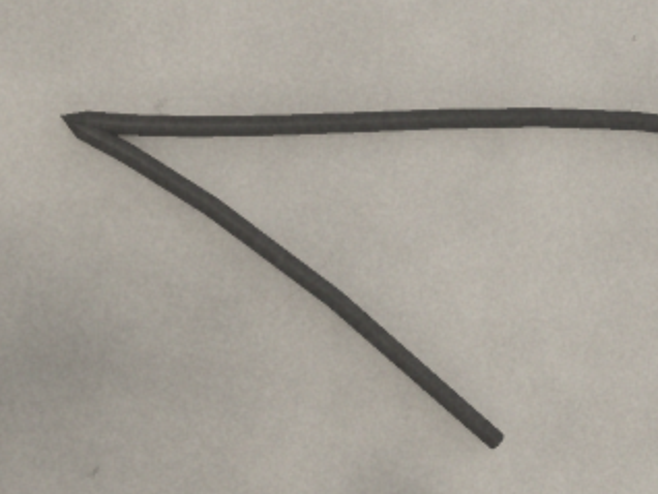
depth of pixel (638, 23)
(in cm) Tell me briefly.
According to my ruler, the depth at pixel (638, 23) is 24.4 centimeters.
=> Depth: 24.4 centimeters.
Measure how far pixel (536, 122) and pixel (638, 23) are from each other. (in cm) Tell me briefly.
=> Straight line: 3.3 centimeters.
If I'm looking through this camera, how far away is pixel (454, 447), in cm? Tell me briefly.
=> 23.7 centimeters.
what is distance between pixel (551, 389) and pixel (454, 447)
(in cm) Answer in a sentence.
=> It comes to 2.4 centimeters.
